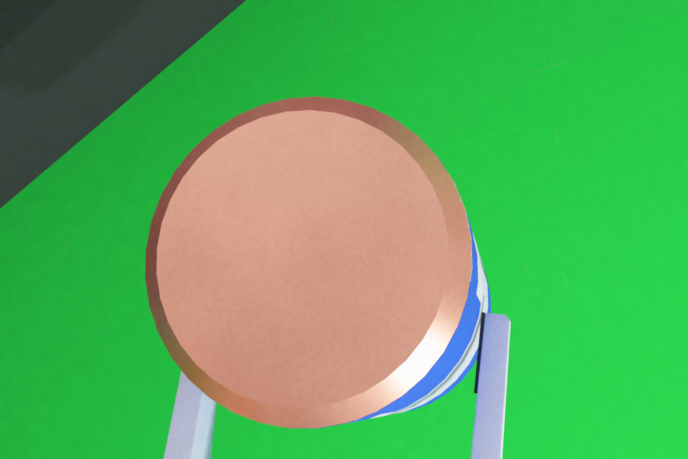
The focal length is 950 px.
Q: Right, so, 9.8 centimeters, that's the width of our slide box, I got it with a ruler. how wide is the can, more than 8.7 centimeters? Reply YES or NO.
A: NO
